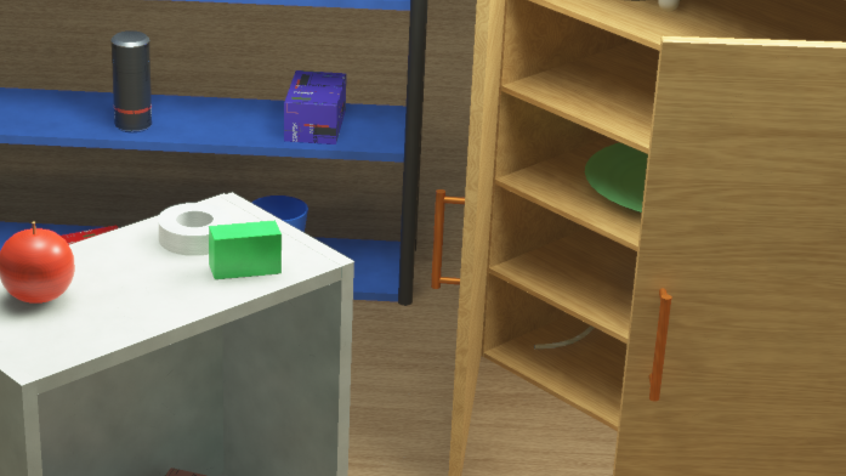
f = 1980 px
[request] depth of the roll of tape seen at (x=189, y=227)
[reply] 1.67 m
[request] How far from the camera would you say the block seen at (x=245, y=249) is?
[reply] 1.62 m
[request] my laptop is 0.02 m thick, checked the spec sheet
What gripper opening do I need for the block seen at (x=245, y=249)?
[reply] 0.06 m
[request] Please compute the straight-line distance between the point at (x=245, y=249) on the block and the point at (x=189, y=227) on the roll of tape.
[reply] 0.07 m
